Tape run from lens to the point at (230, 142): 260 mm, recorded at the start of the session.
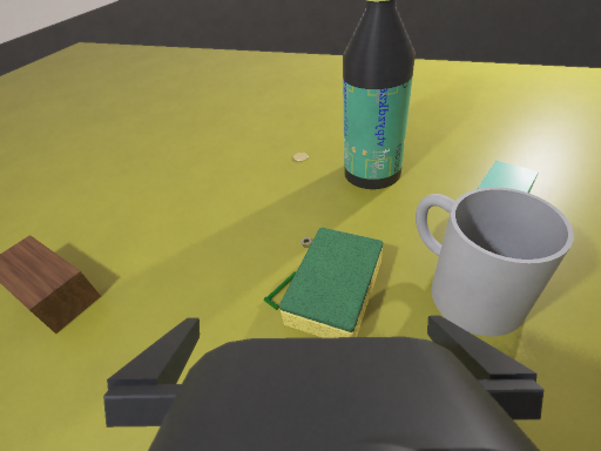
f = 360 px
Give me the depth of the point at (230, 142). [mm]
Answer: 260 mm
